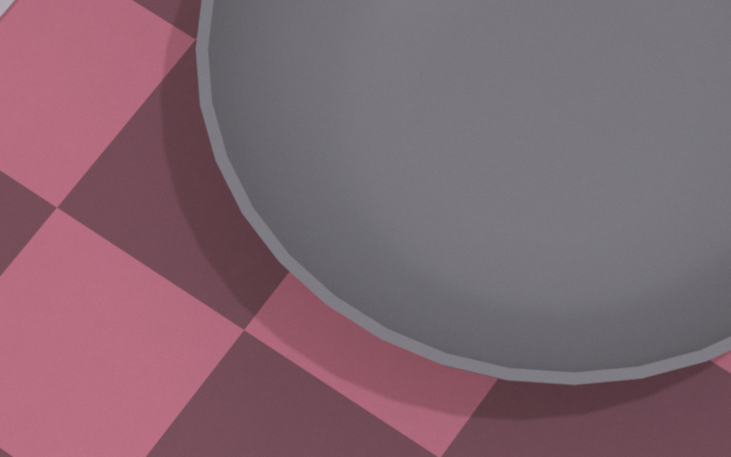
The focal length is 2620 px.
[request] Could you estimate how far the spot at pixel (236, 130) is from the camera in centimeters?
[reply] 64.6 cm
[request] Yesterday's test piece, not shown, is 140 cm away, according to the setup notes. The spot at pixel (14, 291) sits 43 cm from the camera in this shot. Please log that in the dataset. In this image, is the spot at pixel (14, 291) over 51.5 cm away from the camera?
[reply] No
